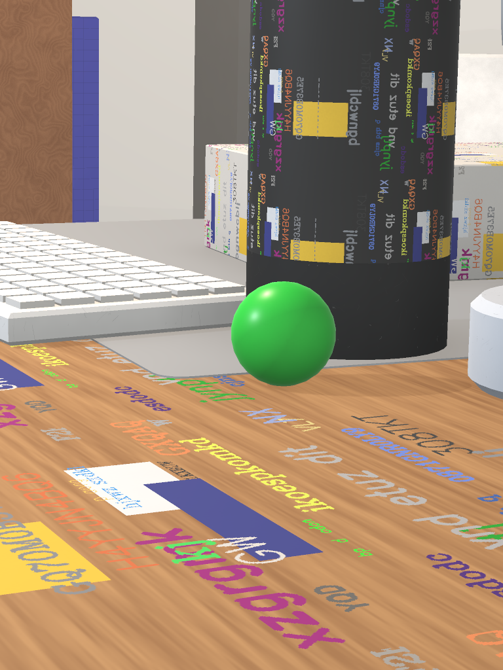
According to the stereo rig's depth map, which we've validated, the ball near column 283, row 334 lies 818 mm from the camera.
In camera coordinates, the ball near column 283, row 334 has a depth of 818 mm.
